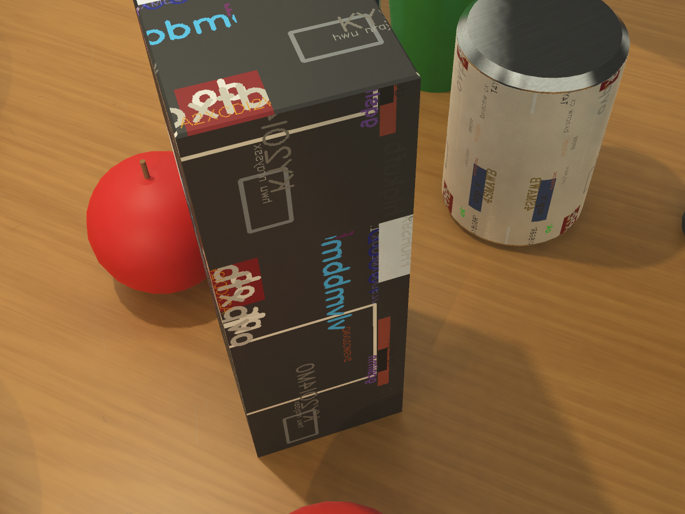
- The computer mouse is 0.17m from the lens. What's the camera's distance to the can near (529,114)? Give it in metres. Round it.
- About 0.36m.
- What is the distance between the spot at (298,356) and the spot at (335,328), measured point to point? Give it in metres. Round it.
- About 0.02m.
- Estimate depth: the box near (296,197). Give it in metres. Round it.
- About 0.25m.
